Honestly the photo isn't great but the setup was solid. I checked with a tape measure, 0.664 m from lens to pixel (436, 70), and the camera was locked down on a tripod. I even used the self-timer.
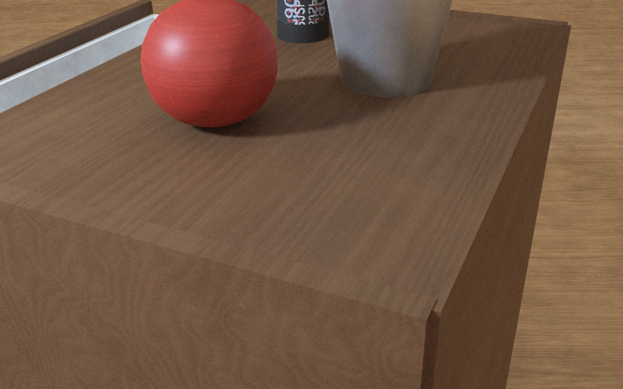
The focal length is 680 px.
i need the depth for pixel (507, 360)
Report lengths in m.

0.984

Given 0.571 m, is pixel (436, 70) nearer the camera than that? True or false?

False.

